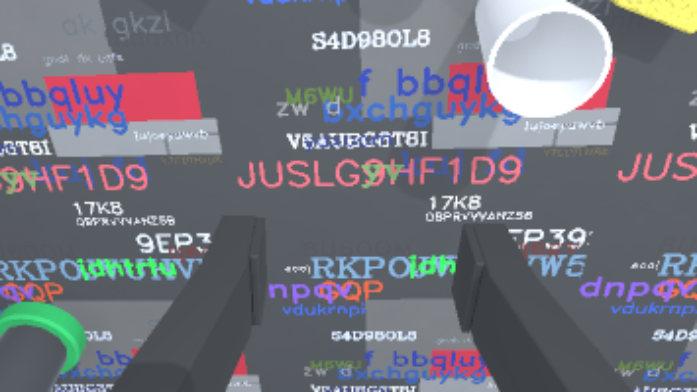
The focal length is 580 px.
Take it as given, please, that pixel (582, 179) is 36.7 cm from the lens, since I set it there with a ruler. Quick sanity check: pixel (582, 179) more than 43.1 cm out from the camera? no
